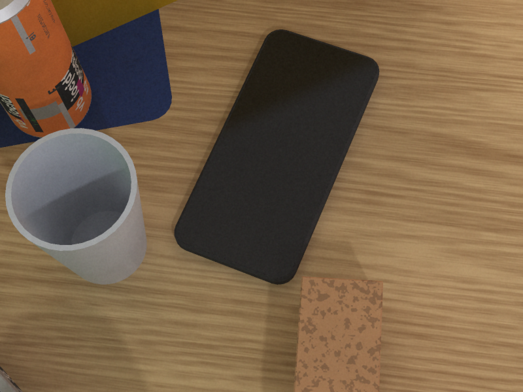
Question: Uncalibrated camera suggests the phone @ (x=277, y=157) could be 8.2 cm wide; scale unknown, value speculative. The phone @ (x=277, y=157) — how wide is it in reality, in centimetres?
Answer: 7.6 cm or so.

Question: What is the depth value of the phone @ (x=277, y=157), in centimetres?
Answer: Close to 58.8 cm.

